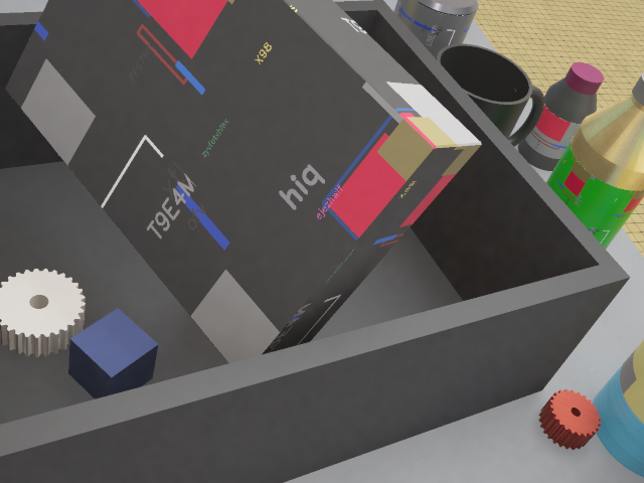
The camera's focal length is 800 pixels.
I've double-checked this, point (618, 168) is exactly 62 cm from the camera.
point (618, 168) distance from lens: 62 cm
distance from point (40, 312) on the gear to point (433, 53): 43 cm
